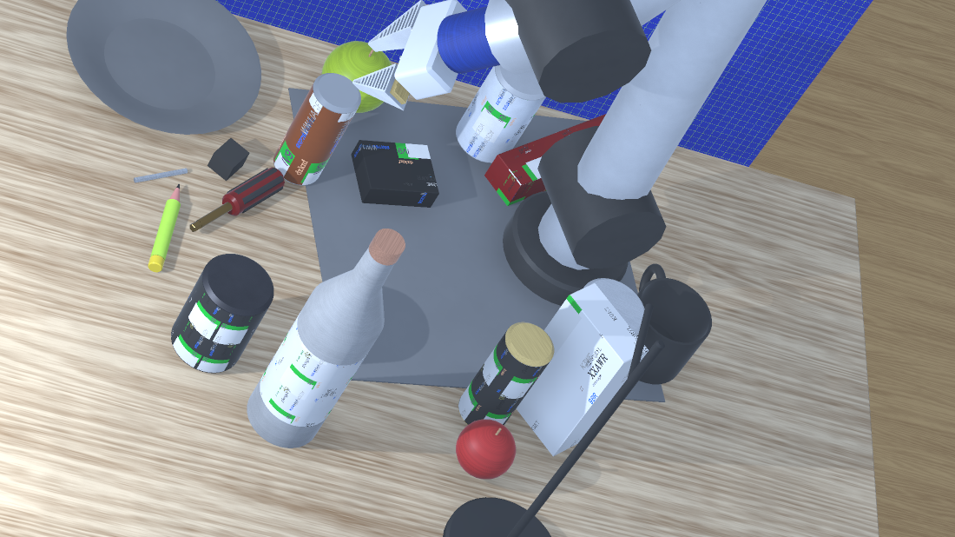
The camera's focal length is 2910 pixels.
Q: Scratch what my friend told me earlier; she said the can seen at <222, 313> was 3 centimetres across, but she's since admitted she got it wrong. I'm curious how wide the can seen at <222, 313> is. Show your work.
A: Depth ≈ 285.5 cm
Opposite edges: (189, 295), (254, 331)
Span in the image = √((254 − 189)² + (331 − 295)²) = 74 px
True span = depth × span in the image ÷ focal length = 285.5 × 74 ÷ 2910 = 7.3 cm
